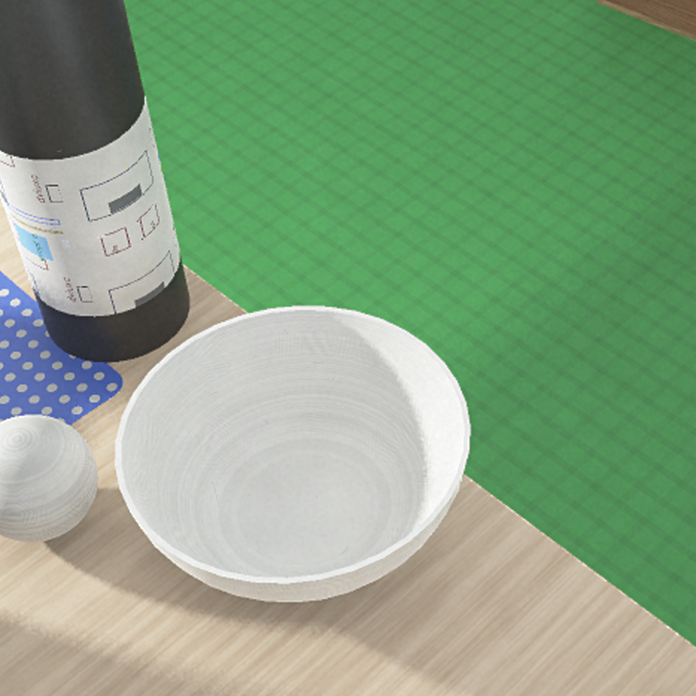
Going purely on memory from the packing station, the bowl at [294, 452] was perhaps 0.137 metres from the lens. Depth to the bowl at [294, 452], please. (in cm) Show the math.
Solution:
True size ≈ 17.8 cm
Endpoints: (115, 453), (467, 453)
Apparent size = 467 - 115 = 352 px
Focal length ≈ 1400 px
Distance from the camera = focal length × true size / apparent size = 1400 × 17.8 / 352 = 70.8 cm
